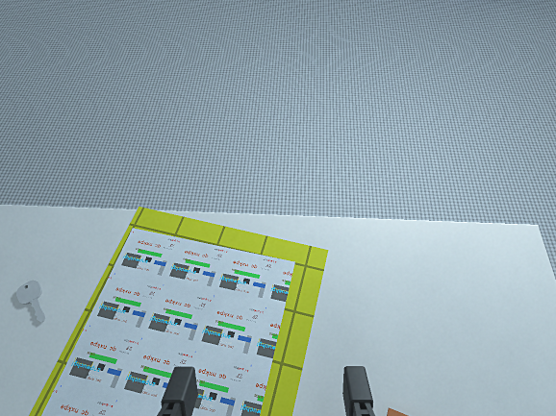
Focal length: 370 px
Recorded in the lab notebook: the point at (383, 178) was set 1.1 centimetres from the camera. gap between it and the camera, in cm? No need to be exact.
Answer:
I think there's been a mix-up: it looks like 129 centimetres, not 1.1 centimetres.
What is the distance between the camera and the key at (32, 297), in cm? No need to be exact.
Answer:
Approx. 43 centimetres.
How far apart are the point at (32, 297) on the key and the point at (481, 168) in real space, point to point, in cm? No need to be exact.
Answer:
Approx. 135 centimetres.
